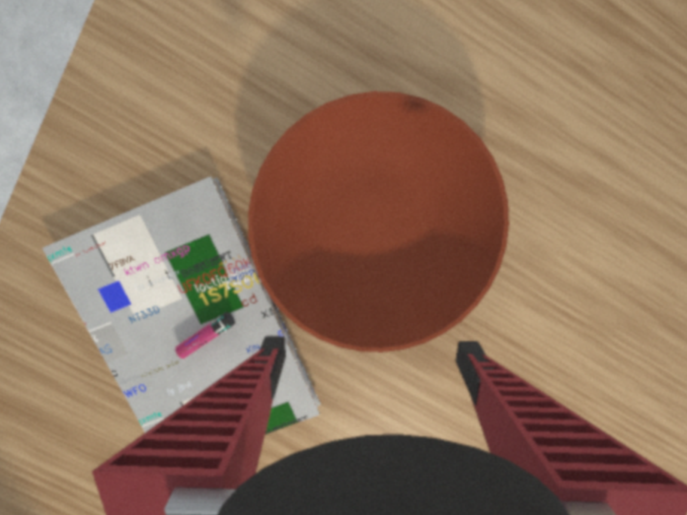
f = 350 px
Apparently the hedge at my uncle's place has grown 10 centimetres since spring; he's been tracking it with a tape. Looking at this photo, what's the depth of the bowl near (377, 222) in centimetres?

24.4 centimetres.

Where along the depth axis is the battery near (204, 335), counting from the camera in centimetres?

23.7 centimetres.

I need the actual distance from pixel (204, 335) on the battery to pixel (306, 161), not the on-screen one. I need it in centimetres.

13.4 centimetres.

